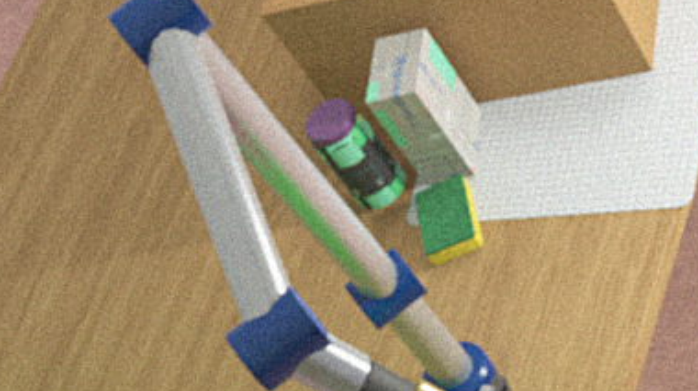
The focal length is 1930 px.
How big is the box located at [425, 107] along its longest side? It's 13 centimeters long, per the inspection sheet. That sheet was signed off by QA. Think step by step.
True span ~ 13.0 cm (your figure)
No estimate is needed, so the answer is 13.0 cm.
